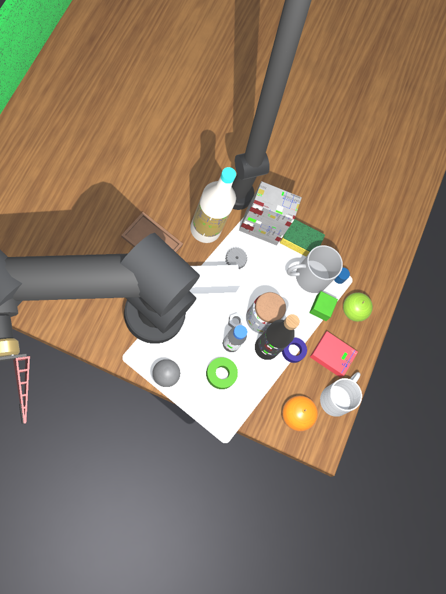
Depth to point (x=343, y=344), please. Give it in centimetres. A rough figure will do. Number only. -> 189
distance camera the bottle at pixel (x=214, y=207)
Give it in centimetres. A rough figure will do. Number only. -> 175
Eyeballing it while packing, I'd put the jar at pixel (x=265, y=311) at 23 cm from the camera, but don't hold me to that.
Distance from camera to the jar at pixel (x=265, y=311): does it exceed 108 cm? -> Yes.
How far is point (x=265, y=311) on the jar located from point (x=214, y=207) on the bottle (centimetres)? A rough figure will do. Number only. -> 26
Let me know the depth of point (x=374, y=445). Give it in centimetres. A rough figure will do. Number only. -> 278
